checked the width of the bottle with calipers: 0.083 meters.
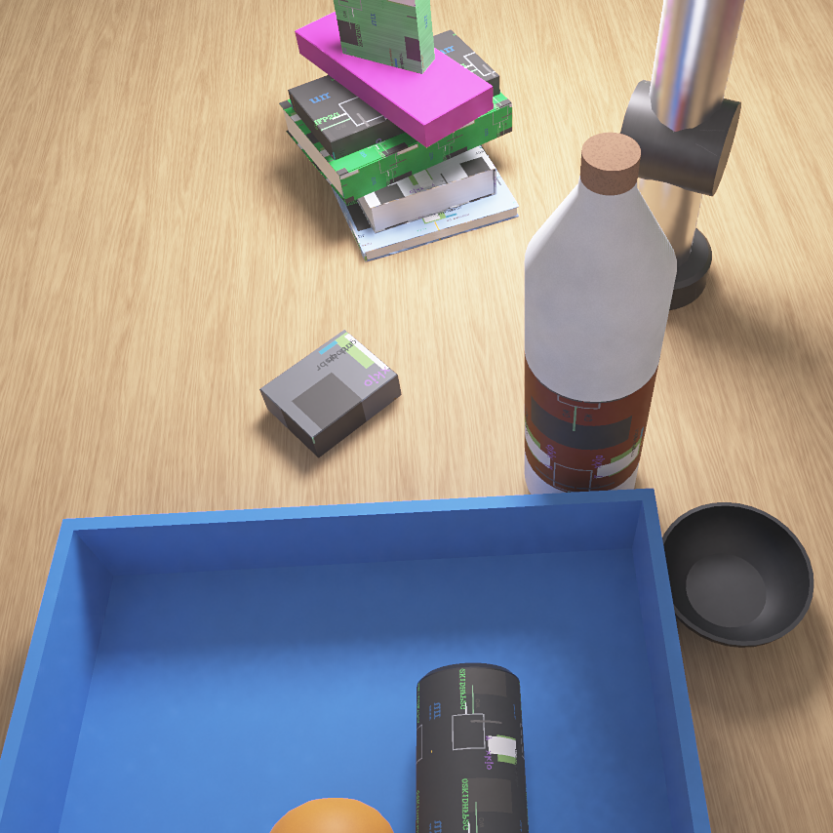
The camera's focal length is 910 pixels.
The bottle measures 0.083 meters across.
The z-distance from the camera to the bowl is 0.663 meters.
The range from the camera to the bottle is 0.508 meters.
